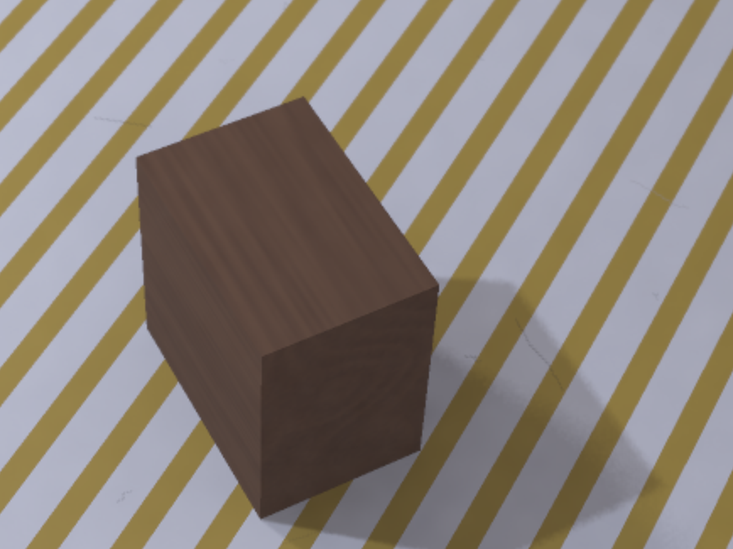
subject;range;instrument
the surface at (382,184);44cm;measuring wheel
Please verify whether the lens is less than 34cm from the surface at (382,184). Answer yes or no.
No.

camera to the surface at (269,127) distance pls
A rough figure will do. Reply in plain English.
38cm.

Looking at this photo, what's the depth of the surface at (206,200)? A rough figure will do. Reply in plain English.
It's 37cm away.

